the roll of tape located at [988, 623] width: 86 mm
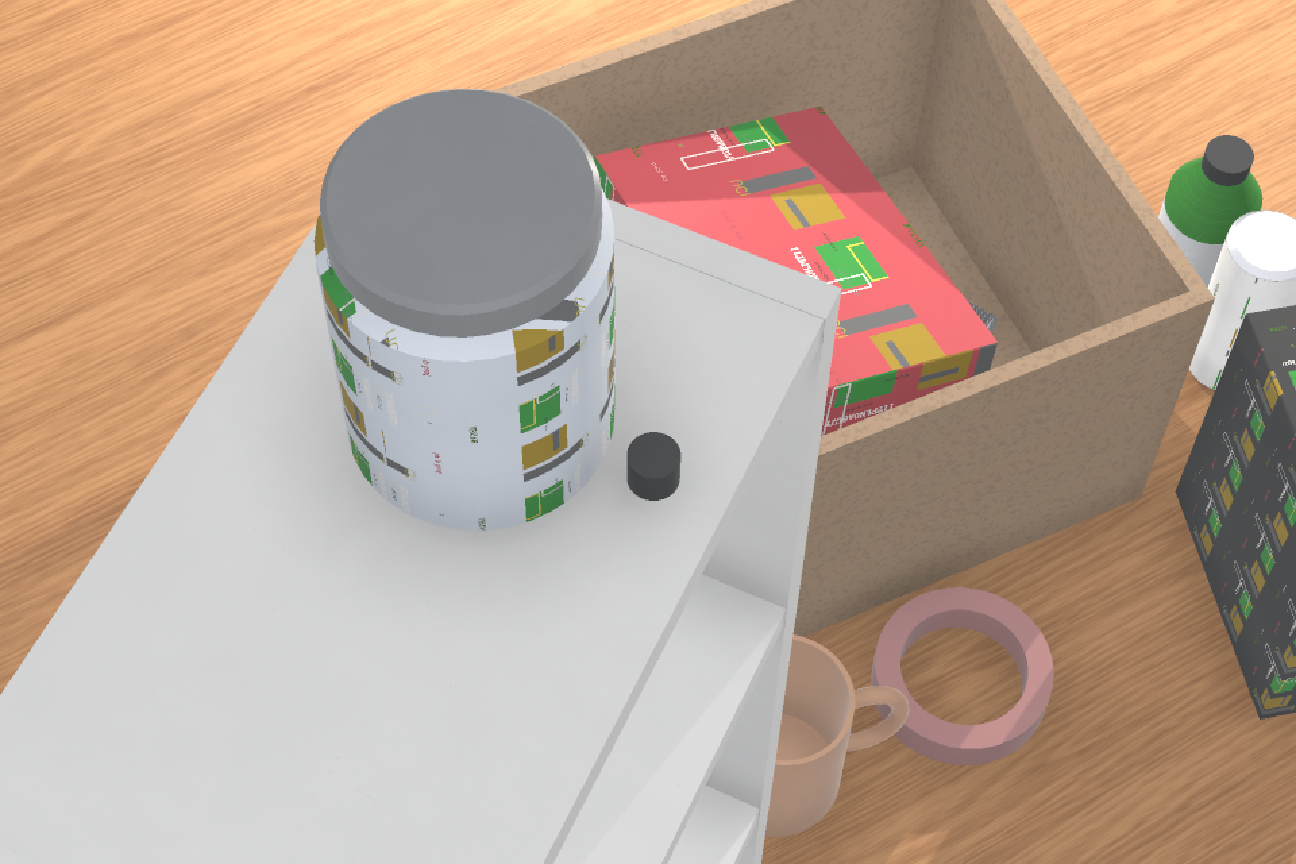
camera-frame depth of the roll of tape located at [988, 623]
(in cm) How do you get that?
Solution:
Actual size ≈ 8.6 cm (given)
Edges: (875, 651), (1047, 701)
Size in the image = sqrt((1047 - 875)^2 + (701 - 651)^2) = 179 px
Focal length ≈ 2400 px
Depth = focal length * actual size / size in the image = 2400 * 8.6 / 179 = 115.3 cm
